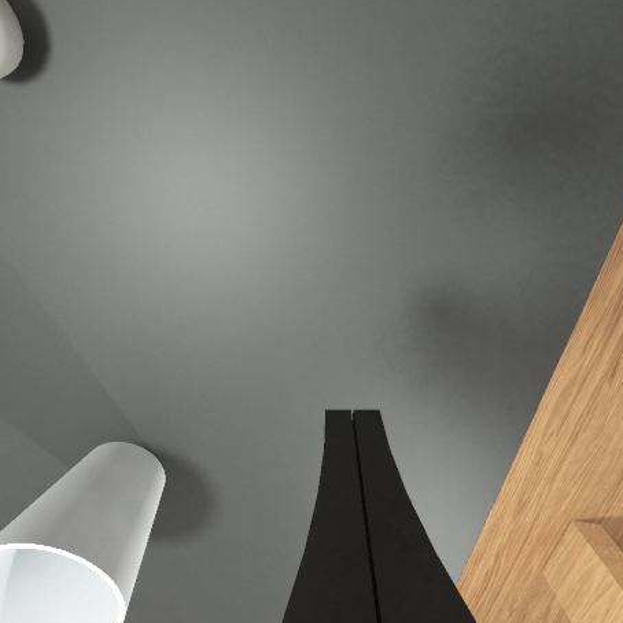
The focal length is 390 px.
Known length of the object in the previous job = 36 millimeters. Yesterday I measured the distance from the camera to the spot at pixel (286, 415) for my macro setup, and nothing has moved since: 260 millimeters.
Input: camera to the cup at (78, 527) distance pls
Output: The camera is 193 millimeters from the cup at (78, 527).
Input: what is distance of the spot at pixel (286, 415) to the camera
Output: Depth: 260 millimeters.
